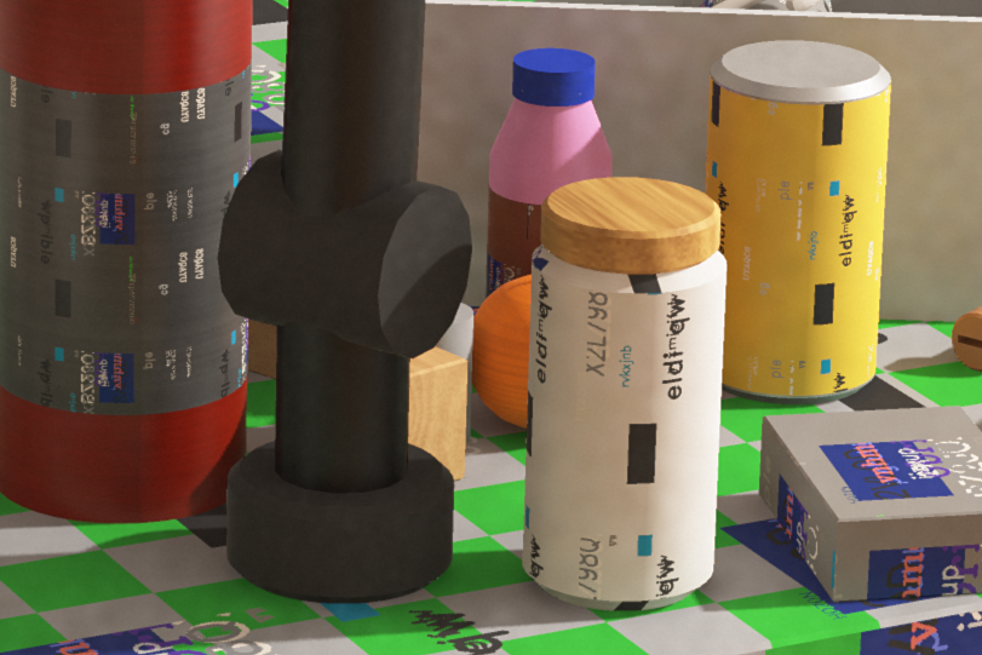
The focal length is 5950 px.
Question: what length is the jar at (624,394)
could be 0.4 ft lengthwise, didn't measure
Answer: roughly 0.5 ft

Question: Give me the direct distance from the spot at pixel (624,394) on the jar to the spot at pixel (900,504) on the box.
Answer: roughly 0.4 ft

